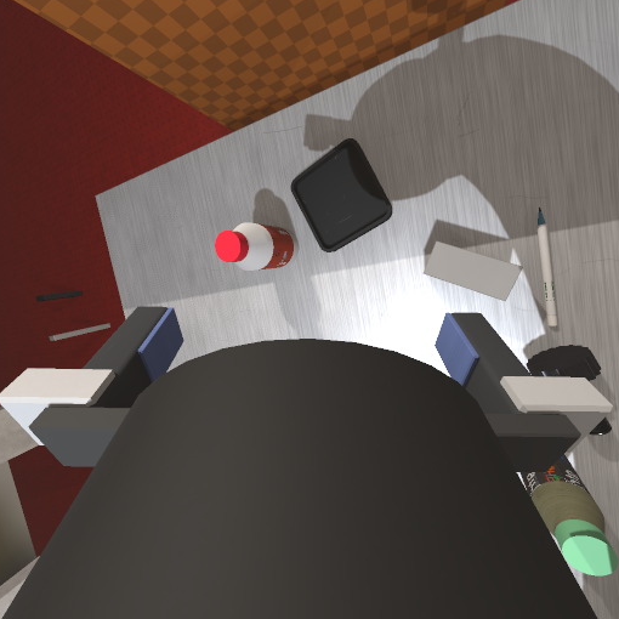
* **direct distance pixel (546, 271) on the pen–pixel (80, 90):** 102.9 inches
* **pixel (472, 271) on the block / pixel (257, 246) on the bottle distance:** 7.9 inches
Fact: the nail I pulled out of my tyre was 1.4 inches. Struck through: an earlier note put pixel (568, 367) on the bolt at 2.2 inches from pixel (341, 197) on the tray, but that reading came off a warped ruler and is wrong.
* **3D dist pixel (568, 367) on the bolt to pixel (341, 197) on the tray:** 10.4 inches
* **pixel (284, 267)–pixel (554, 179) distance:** 11.3 inches
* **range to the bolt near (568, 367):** 9.1 inches
